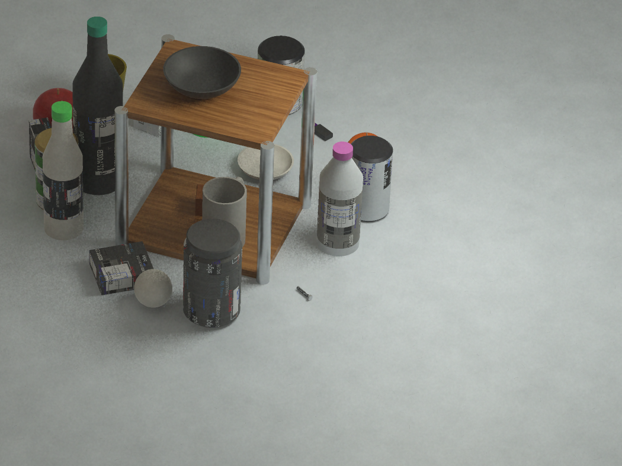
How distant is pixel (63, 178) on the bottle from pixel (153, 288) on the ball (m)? About 0.22 m
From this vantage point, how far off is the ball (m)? About 4.74 m
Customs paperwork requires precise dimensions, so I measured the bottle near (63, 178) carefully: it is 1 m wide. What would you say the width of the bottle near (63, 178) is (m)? I think there's been a mix-up: it looks like 0.06 m, not 1 m.
